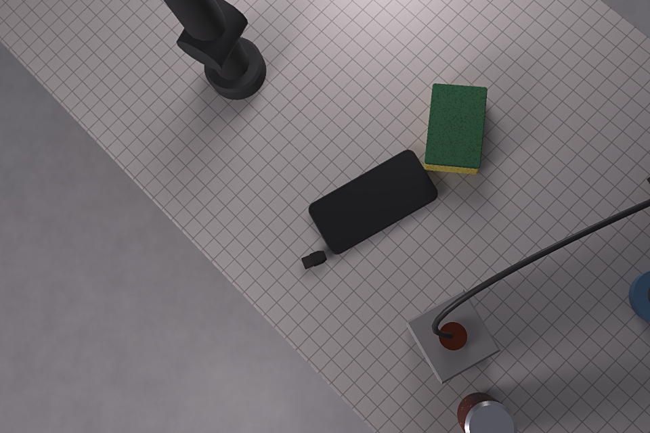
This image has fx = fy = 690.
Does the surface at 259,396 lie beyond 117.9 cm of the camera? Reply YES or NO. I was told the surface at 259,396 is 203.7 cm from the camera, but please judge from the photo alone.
YES.
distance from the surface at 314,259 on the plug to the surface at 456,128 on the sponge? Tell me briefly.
About 24.3 cm.
